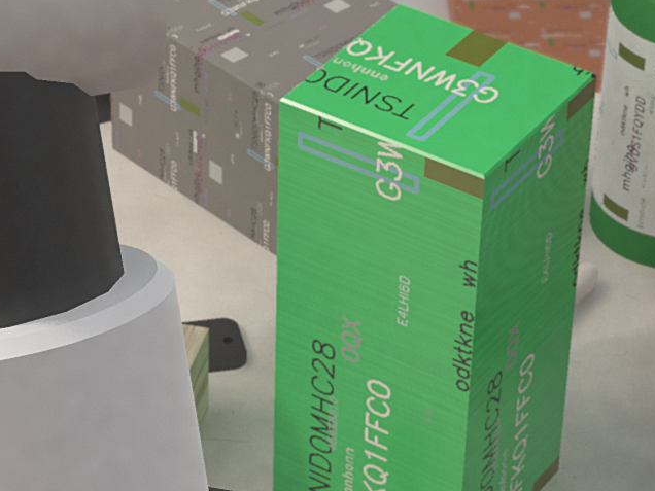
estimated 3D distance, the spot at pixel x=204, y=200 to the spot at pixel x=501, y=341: 24 cm
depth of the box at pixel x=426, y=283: 88 cm
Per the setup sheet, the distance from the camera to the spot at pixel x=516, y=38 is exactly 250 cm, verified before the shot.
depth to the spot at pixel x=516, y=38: 250 cm
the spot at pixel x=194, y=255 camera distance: 106 cm
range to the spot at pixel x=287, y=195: 87 cm
